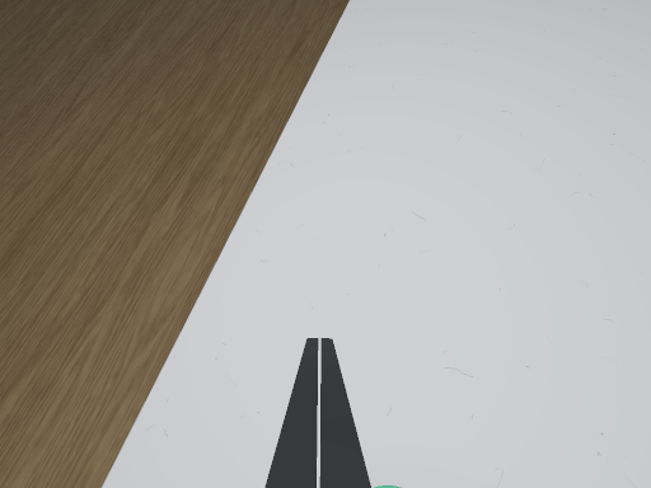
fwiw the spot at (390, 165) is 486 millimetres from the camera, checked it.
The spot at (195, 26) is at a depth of 2330 millimetres.
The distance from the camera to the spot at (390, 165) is 486 millimetres.
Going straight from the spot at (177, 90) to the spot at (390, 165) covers 1777 millimetres.
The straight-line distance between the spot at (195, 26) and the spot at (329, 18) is 615 millimetres.
